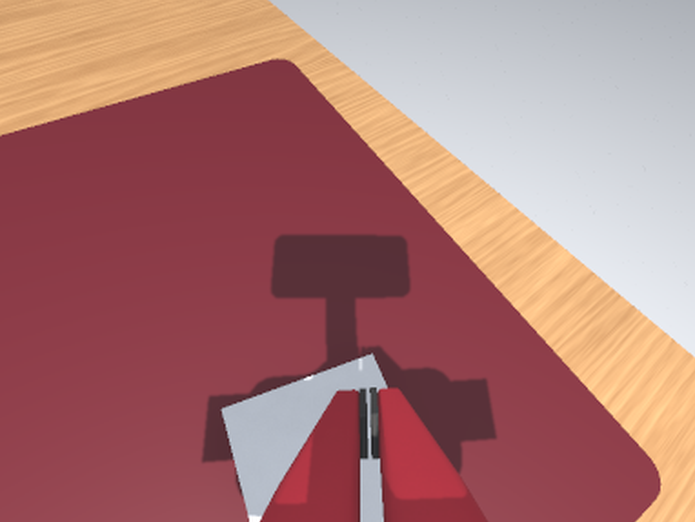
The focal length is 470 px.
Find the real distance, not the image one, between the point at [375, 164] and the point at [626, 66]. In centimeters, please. Just about 169.5 centimetres.
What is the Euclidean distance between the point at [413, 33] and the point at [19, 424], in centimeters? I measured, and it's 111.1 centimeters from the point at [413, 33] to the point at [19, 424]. Straight line: 111.1 centimetres.
